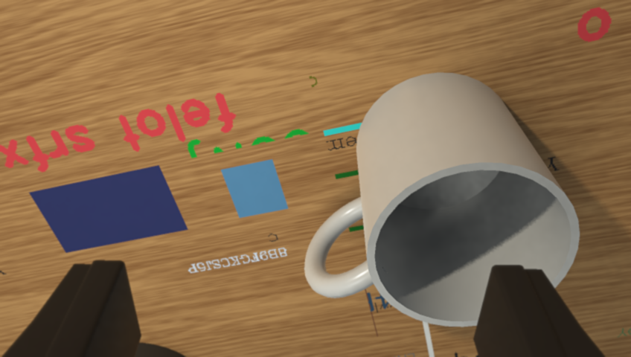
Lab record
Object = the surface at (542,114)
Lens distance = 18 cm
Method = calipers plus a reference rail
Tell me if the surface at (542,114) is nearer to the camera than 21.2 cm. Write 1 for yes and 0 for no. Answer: 1
